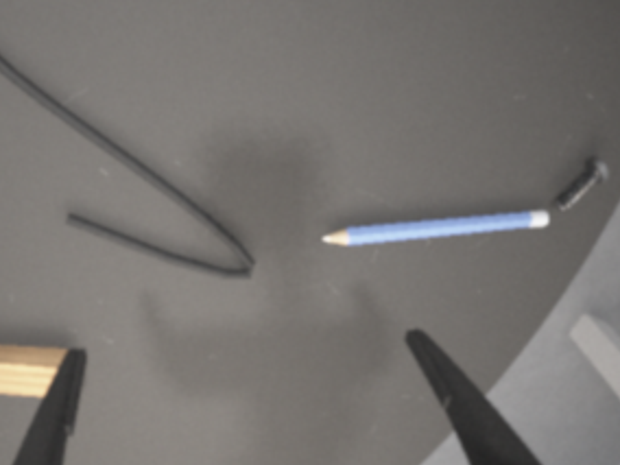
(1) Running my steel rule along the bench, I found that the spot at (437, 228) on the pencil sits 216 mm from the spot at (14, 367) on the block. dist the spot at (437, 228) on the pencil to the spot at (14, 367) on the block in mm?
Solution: That's given as 216 mm.
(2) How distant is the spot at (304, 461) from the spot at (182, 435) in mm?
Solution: Straight line: 95 mm.
